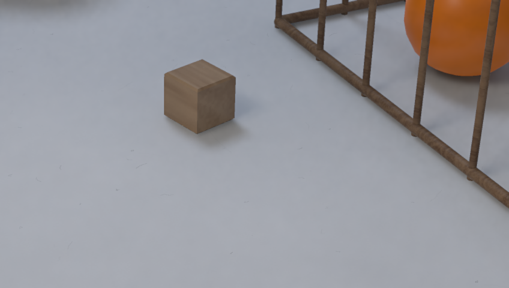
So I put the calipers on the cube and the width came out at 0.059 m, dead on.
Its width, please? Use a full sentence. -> The physical width of the cube comes out to 0.059 m.
